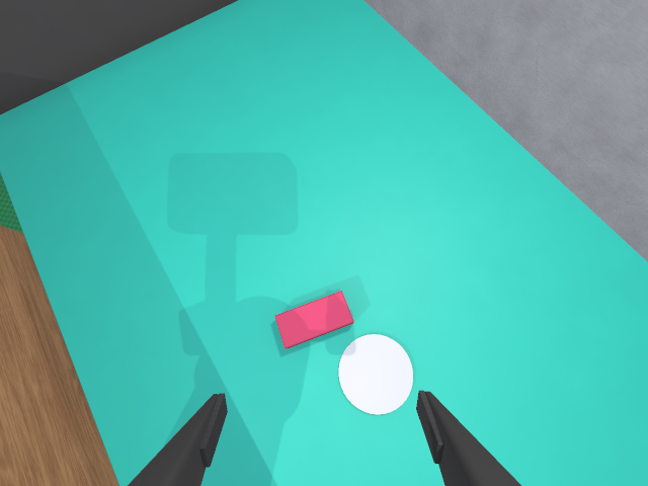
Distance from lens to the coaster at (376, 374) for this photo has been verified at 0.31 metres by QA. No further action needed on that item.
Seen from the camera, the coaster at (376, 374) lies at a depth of 0.31 metres.
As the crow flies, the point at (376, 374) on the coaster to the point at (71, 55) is 0.571 metres.
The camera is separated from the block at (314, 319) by 0.312 metres.
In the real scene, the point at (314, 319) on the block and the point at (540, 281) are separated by 0.248 metres, point to point.
